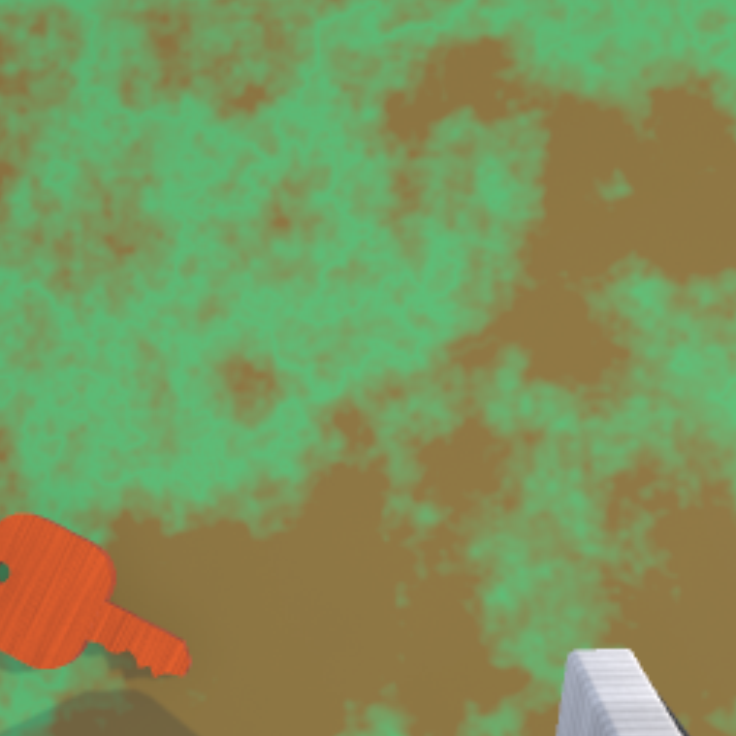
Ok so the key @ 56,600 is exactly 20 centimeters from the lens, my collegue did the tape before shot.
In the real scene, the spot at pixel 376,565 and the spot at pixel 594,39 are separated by 12.9 centimeters, point to point.
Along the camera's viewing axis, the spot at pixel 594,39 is 23.1 centimeters out.
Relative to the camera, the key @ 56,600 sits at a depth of 20 centimeters.
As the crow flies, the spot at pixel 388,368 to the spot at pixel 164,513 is 6.2 centimeters.
